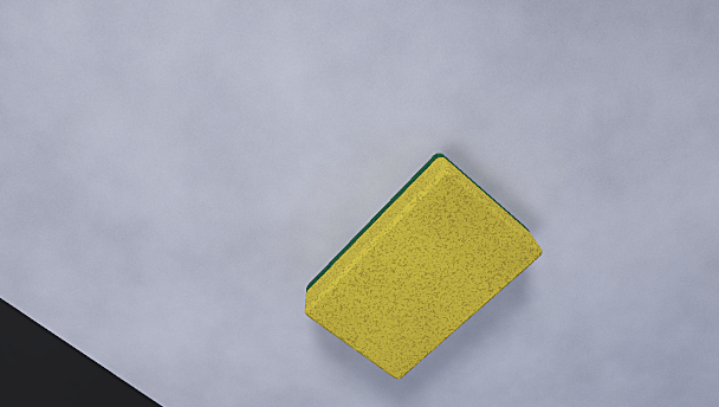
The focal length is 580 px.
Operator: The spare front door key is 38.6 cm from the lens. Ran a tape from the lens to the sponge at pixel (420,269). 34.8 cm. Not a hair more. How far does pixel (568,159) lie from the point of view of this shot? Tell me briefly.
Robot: The distance from the camera to pixel (568,159) is 35.8 cm.
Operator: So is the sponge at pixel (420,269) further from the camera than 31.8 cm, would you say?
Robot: yes
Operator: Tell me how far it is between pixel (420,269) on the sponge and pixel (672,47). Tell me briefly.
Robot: Pixel (420,269) on the sponge and pixel (672,47) are 18.7 cm apart.
